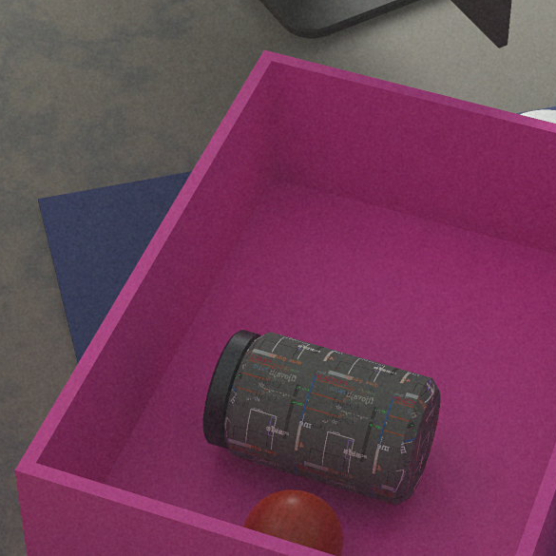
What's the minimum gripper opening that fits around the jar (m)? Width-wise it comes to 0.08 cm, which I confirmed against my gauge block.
It looks closer to 0.08 metres, so I'd double-check that 0.08 cm.
